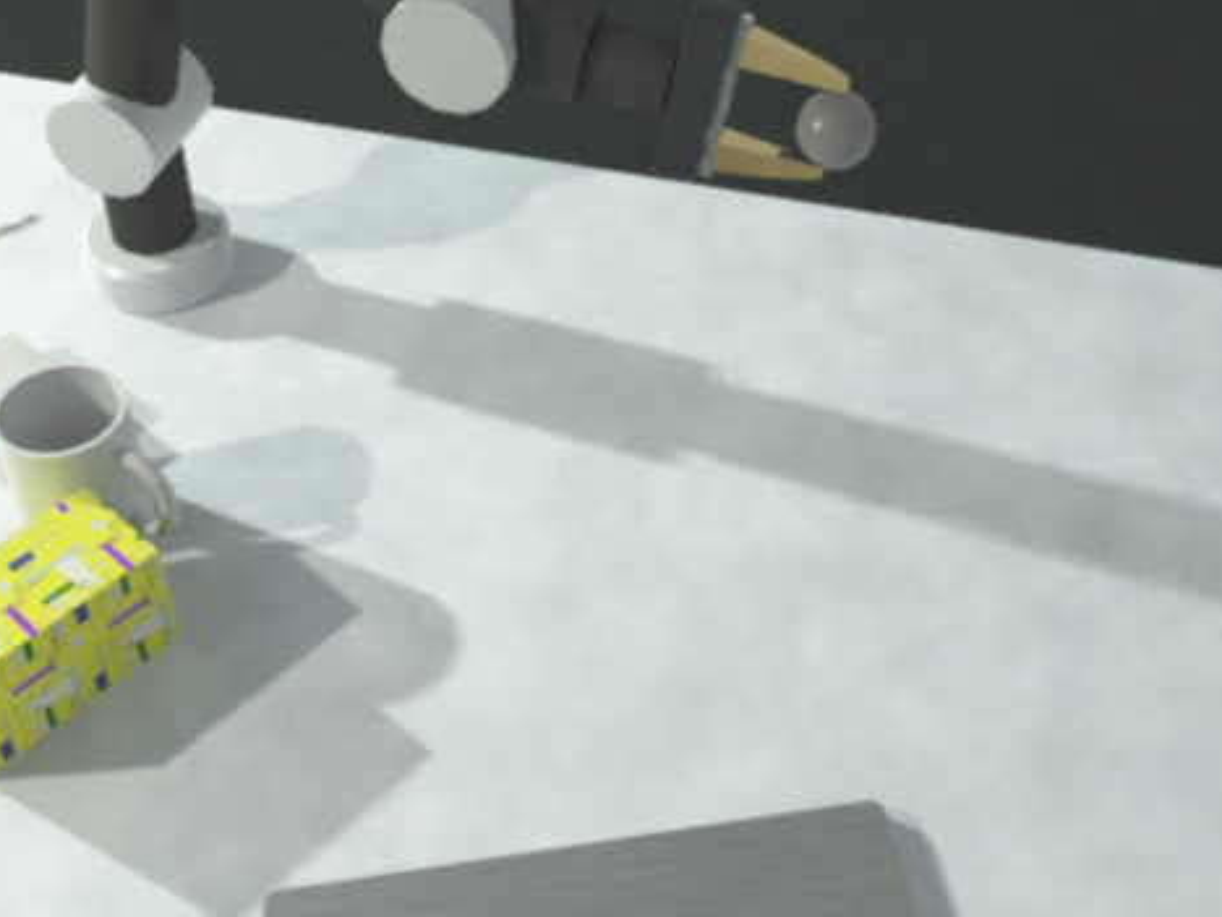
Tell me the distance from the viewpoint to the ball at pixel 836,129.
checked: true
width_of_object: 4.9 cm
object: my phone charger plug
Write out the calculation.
Physical size ≈ 4.0 cm
Edges: (797, 130), (873, 130)
Size in the image = 873 − 797 = 76 px
Focal length ≈ 1810 px
Depth = focal length × physical size / size in the image = 1810 × 4.0 / 76 = 95.3 cm
